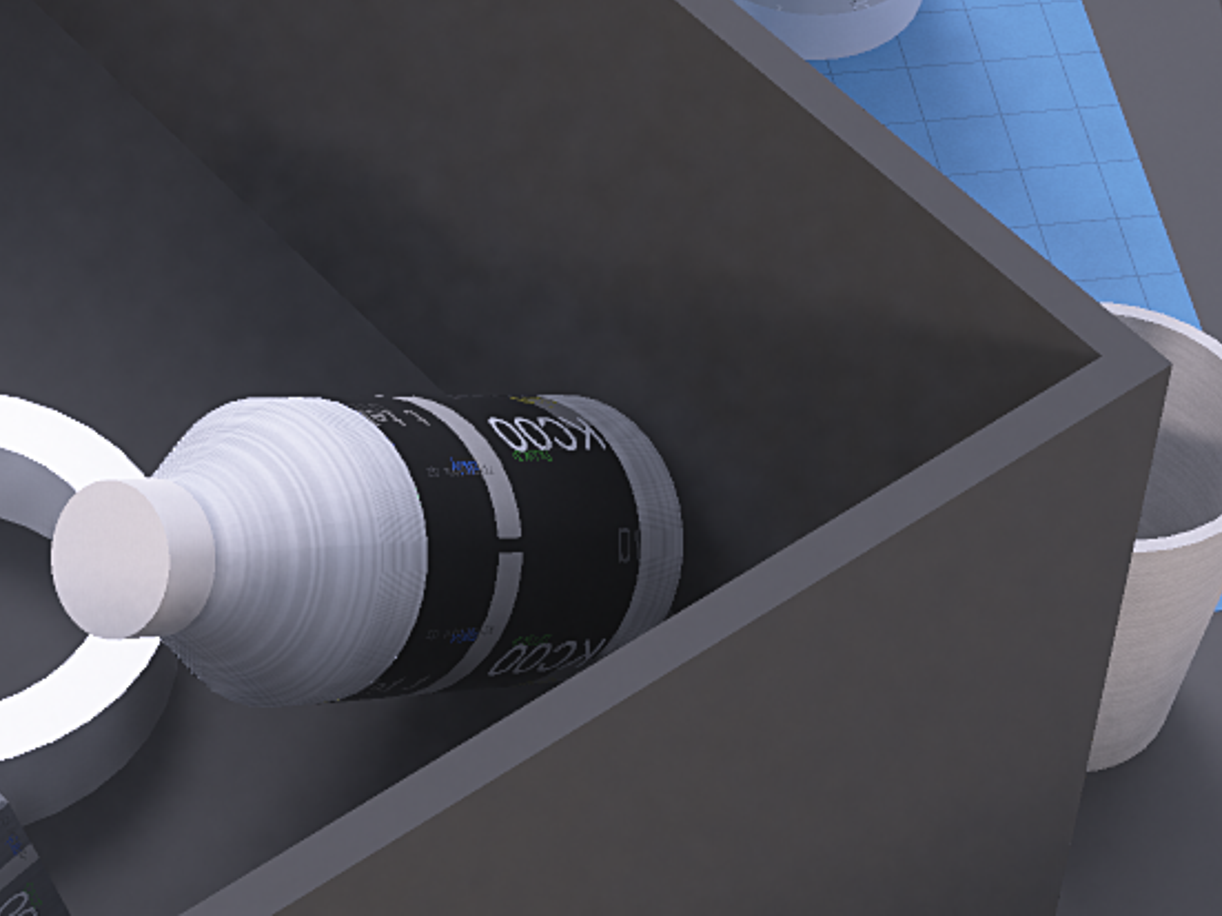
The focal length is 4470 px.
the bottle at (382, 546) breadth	0.058 m
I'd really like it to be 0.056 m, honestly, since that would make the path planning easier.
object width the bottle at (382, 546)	0.058 m
